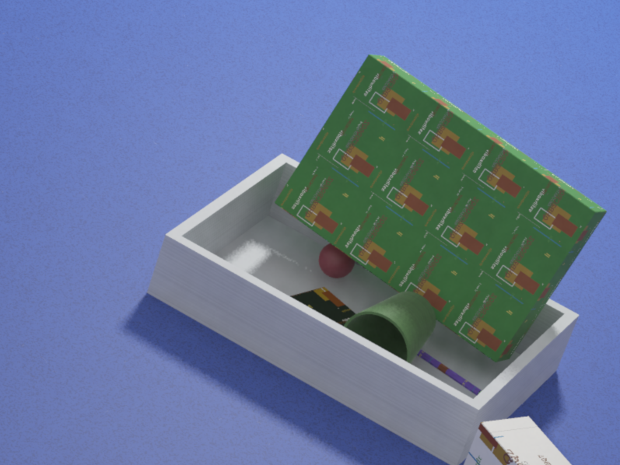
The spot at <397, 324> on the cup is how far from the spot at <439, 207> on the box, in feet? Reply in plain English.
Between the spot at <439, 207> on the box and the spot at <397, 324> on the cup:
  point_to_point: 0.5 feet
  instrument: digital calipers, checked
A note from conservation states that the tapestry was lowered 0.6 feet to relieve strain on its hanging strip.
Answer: Straight-line distance, the spot at <439, 207> on the box to the spot at <397, 324> on the cup: 0.5 feet.
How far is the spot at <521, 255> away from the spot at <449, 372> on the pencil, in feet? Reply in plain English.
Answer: The direct distance between the spot at <449, 372> on the pencil and the spot at <521, 255> works out to 0.4 feet.
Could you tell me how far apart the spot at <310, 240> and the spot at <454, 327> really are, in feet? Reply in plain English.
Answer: Taking depth into account, the spot at <310, 240> and the spot at <454, 327> are 0.7 feet apart.
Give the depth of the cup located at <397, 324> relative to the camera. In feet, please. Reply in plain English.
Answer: The camera is separated from the cup located at <397, 324> by 9.6 feet.
